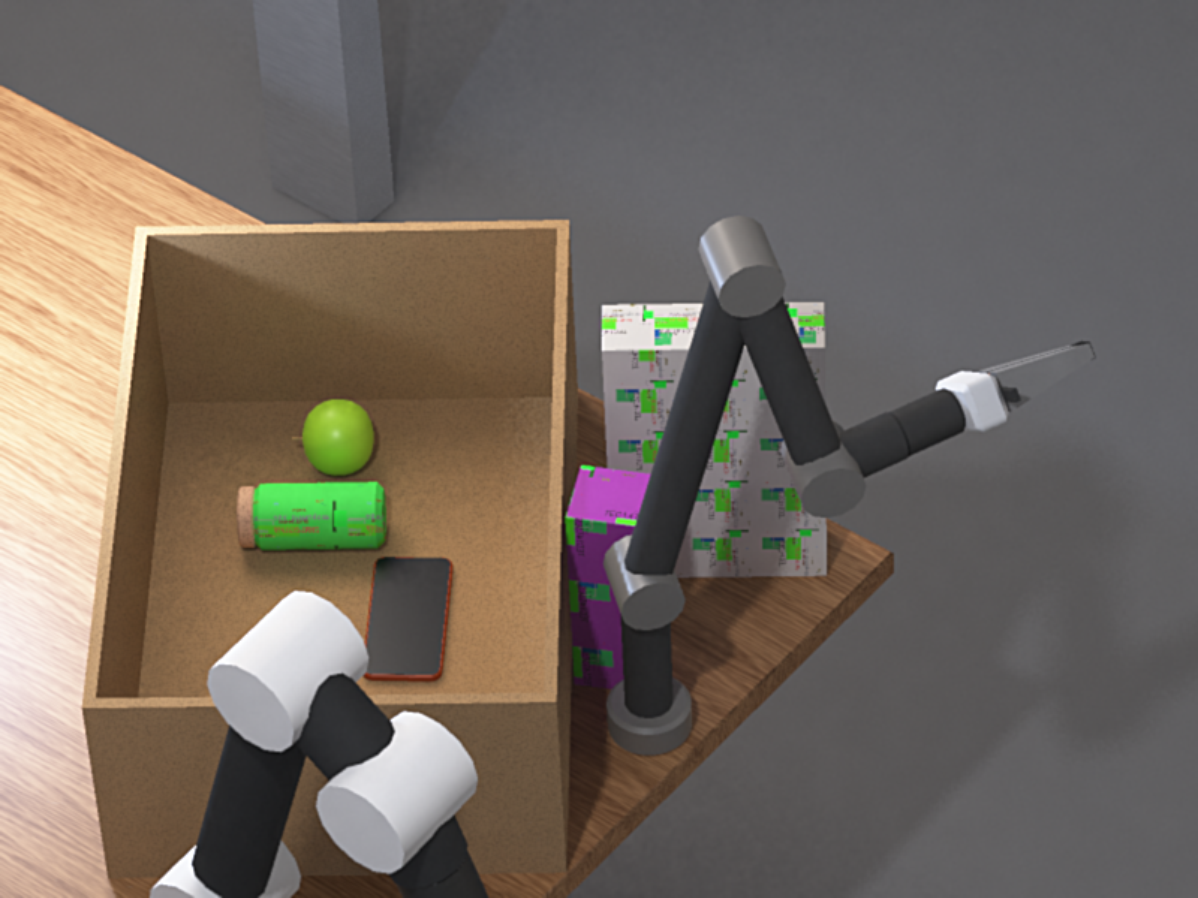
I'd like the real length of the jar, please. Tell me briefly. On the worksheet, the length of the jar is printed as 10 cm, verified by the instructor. The true length of the jar, not its pixel size, is 10 cm.
